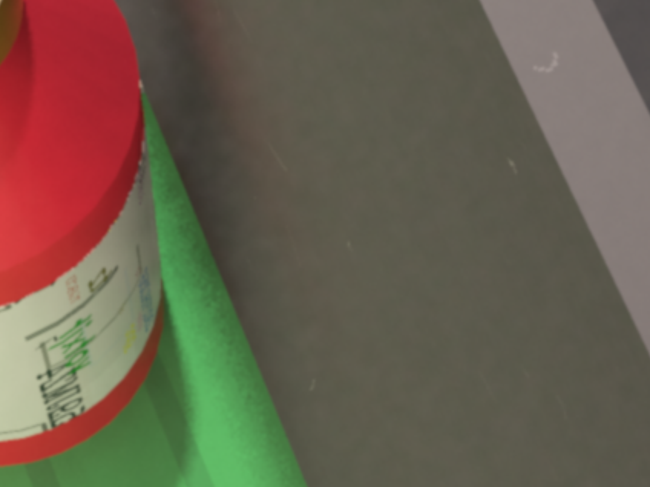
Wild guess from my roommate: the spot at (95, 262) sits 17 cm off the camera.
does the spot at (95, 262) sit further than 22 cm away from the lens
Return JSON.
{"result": true}
